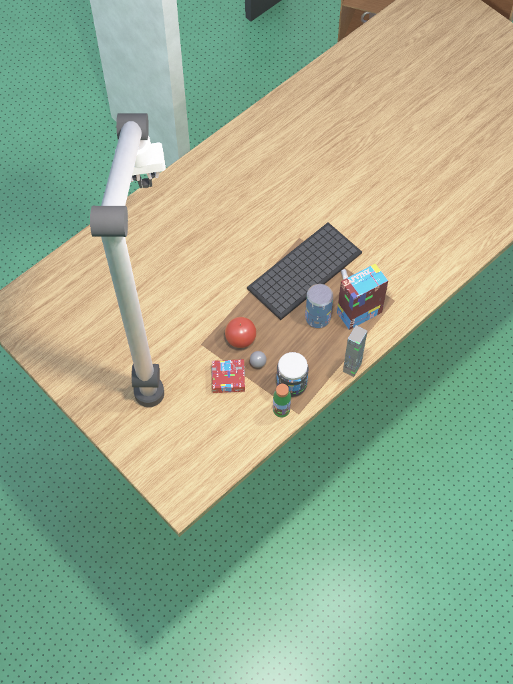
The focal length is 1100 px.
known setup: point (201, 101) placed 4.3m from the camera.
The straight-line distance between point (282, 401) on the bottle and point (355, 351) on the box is 0.2m.
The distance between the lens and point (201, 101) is 4.3m.
